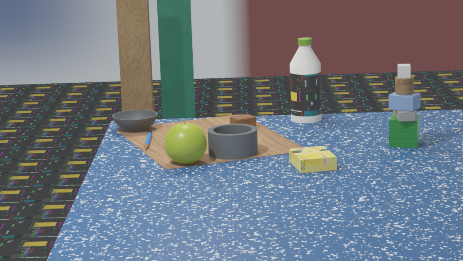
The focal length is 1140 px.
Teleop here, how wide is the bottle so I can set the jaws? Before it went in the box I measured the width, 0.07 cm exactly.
About 0.07 m, going by the photo. Is 0.07 cm a typo?

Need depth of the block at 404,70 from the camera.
2.23 m.

